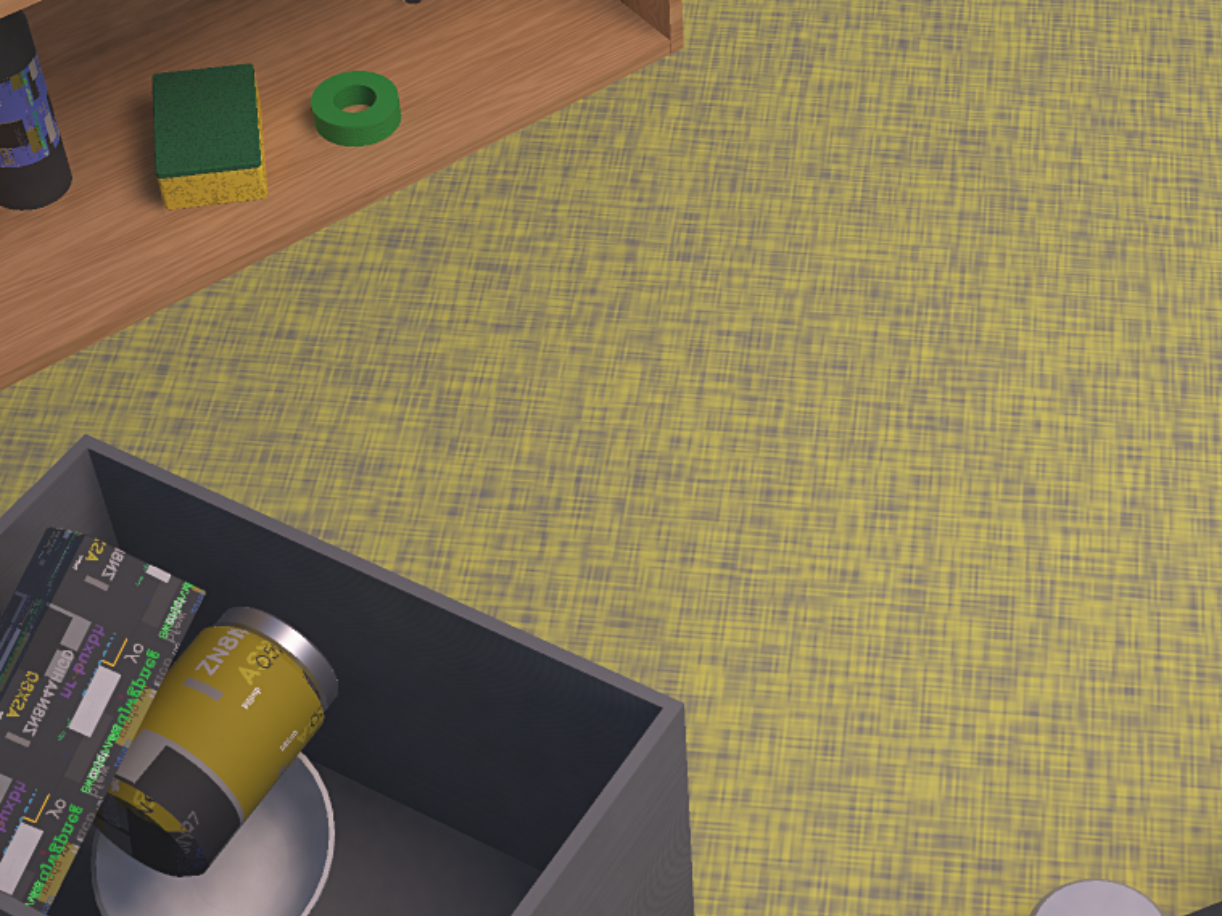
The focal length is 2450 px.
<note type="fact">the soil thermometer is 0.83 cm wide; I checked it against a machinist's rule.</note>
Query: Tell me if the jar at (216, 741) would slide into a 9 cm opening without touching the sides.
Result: yes
